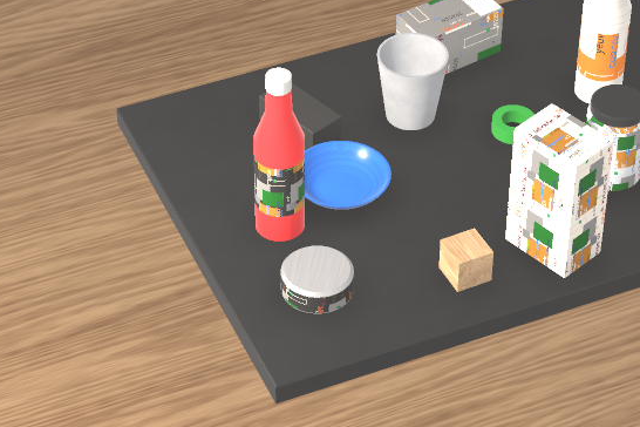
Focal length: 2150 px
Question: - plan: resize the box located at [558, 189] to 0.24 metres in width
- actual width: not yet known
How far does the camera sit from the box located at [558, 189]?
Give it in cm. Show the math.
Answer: Actual size ~ 11.2 cm
Edges: (510, 184), (606, 196)
Size in pixels = sqrt((606 - 510)**2 + (196 - 184)**2) = 97 px
Distance from the camera = focal length * actual size / size in pixels = 2150 * 11.2 / 97 = 248.2 cm
